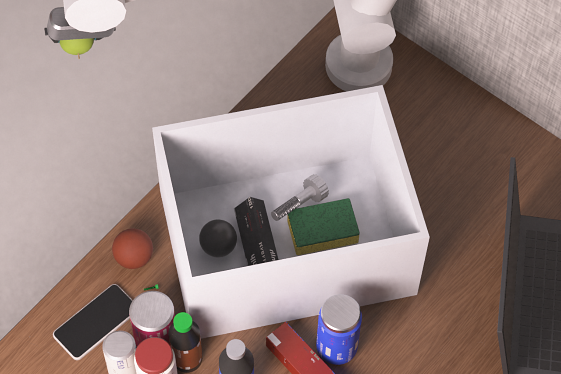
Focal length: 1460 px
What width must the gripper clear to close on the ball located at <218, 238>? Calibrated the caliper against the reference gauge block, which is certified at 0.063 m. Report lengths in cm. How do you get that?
Distance ≈ 254.8 cm
Edges: (199, 238), (236, 238)
Size in the image = 236 - 199 = 37 px
True size = distance · size in the image / focal length = 254.8 · 37 / 1460 = 6.5 cm
